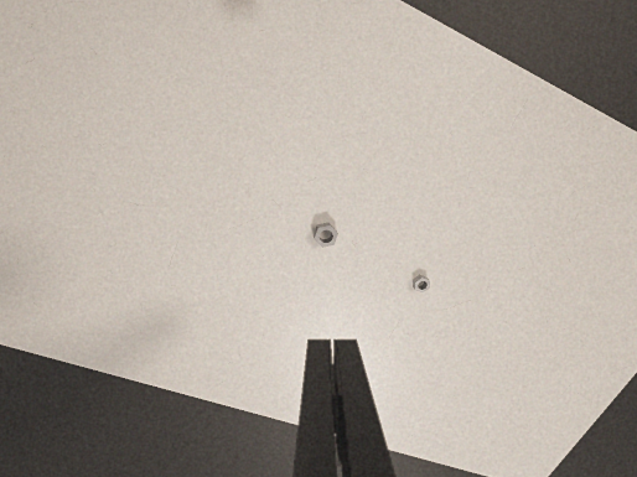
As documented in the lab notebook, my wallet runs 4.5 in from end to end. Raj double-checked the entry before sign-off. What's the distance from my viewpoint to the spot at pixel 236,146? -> ~7.7 in
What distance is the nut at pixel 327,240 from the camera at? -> ~8.5 in
